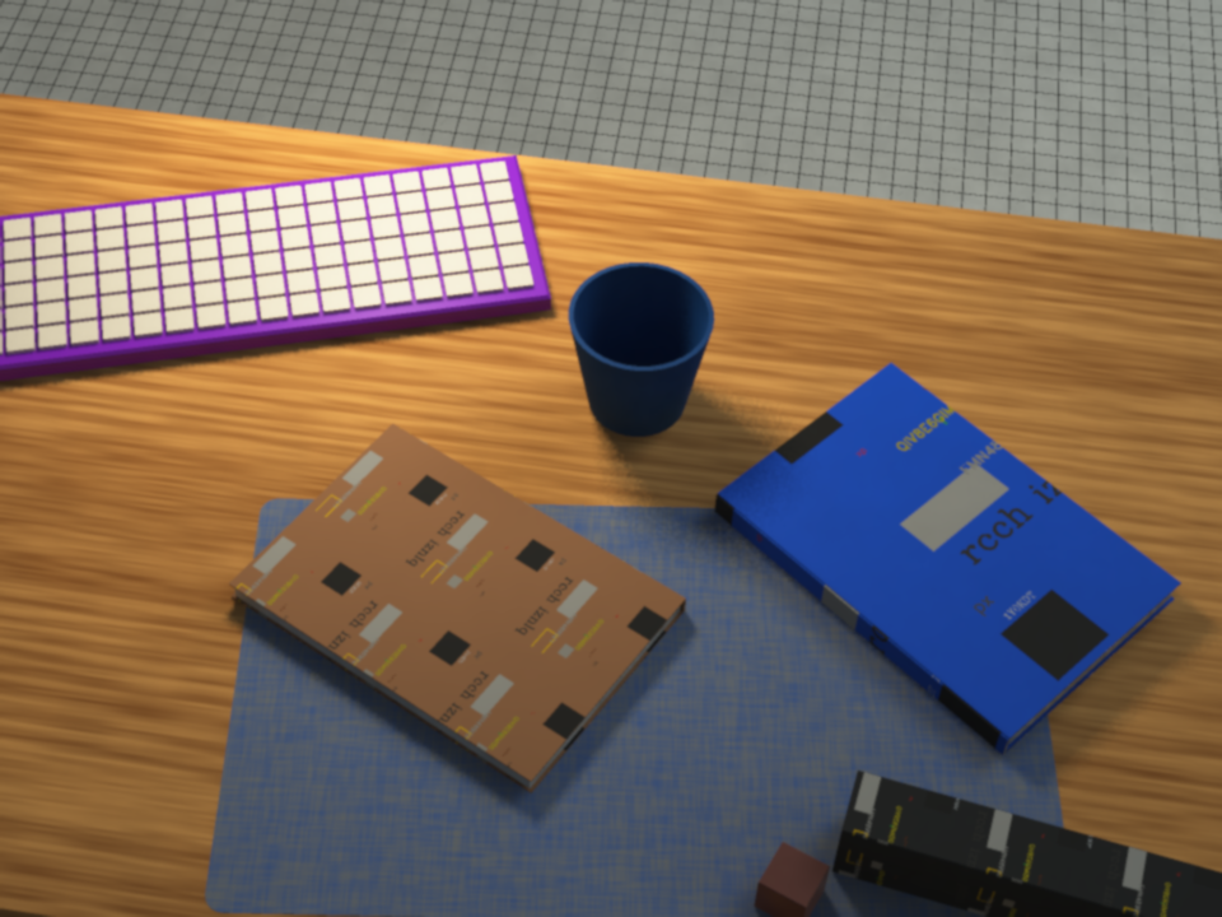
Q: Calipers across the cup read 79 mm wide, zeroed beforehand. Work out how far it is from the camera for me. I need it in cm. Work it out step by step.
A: Physical size = 7.9 cm (given)
Edges: (580, 363), (711, 331)
Size in pixels = sqrt((711 - 580)^2 + (363 - 331)^2) = 135 px
Focal length: about 2060 px
Depth = focal length * physical size / size in pixels = 2060 * 7.9 / 135 = 120.5 cm
